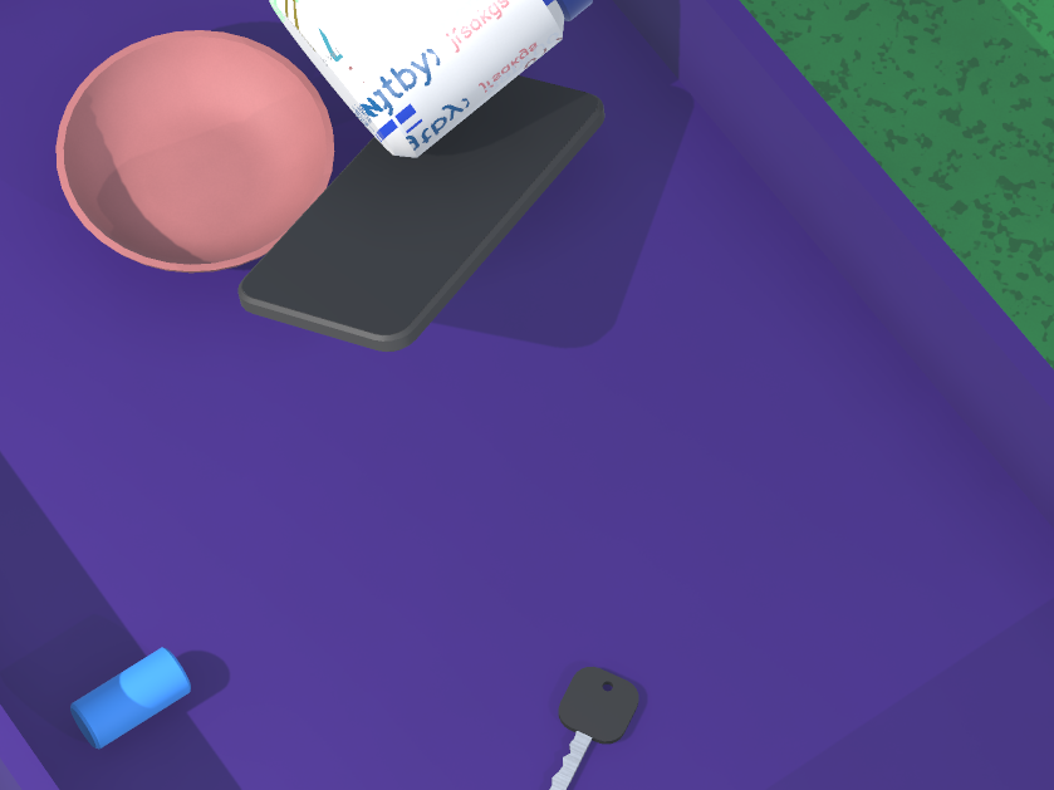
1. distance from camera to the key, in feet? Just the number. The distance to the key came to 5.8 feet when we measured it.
5.8
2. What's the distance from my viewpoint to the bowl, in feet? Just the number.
6.2
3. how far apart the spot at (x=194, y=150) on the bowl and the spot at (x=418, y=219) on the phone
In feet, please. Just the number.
0.4
